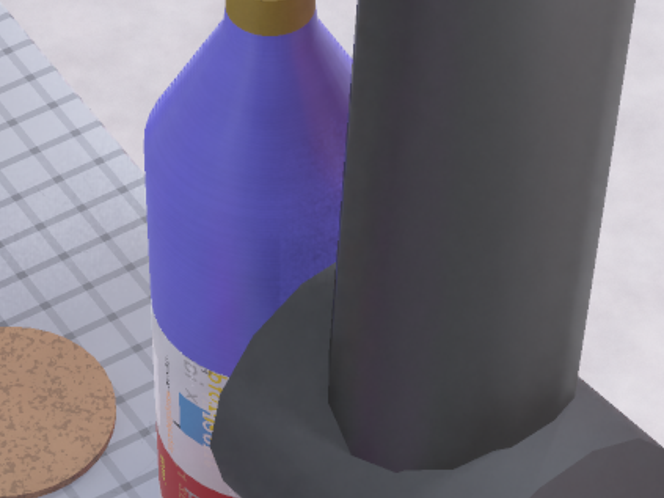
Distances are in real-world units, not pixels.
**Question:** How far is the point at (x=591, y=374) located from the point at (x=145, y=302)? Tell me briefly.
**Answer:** approx 943 millimeters

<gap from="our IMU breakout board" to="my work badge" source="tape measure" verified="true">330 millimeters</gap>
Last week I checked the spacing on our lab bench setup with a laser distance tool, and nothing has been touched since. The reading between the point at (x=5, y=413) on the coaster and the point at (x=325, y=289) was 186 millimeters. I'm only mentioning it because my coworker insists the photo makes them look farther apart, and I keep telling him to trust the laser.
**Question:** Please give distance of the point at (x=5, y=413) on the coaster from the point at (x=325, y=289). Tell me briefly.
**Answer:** 186 millimeters

